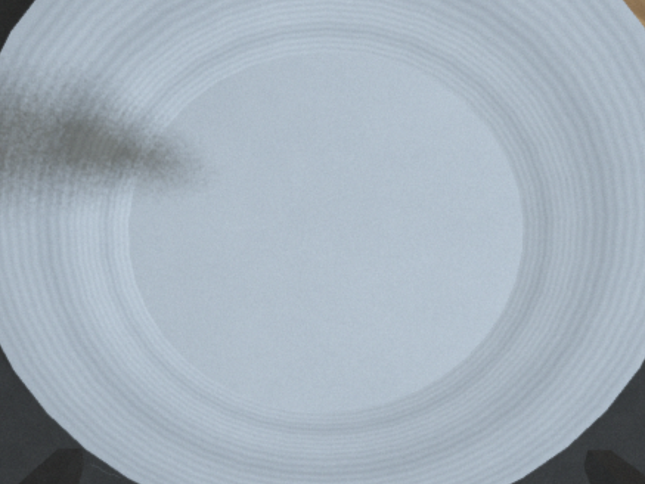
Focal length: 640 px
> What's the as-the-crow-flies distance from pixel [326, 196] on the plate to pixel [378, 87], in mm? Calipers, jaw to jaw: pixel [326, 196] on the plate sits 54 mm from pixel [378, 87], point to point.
54 mm
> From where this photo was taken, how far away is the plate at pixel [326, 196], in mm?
290 mm
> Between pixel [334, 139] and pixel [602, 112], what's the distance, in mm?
112 mm
